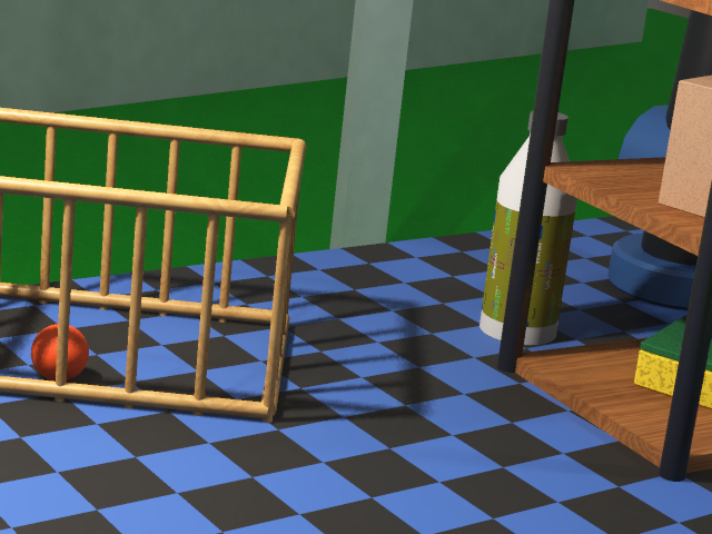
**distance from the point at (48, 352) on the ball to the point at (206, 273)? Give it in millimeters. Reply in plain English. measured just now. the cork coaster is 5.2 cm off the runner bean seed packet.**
As the crow flies, the point at (48, 352) on the ball to the point at (206, 273) is 131 millimeters.

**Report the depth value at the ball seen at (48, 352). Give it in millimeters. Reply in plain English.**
The ball seen at (48, 352) is at a depth of 1095 millimeters.

